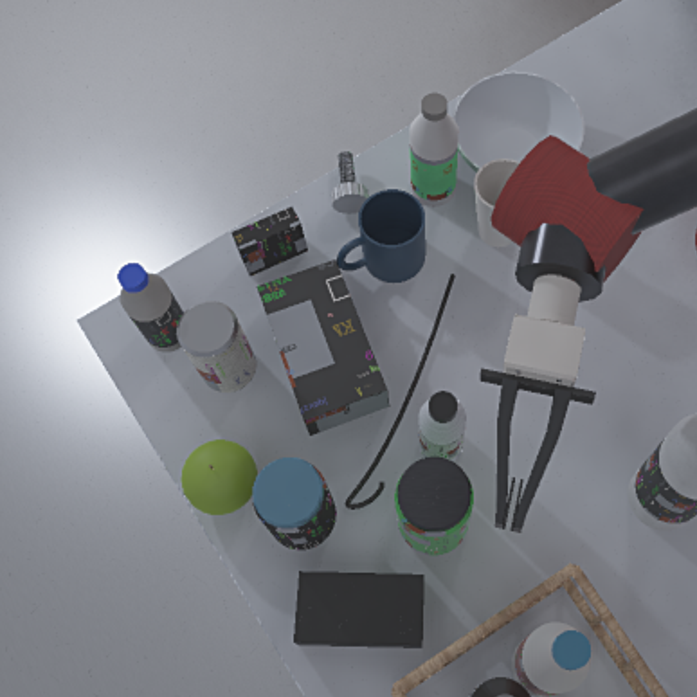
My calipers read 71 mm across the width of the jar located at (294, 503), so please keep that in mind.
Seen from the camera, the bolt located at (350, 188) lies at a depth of 1127 mm.
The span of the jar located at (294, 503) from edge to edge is 71 mm.
